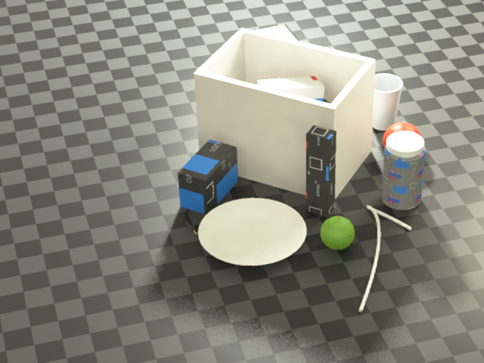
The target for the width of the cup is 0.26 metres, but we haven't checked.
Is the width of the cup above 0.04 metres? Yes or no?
Yes
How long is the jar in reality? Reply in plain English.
Around 0.15 metres, longest side.
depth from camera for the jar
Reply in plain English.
2.27 metres from the camera.
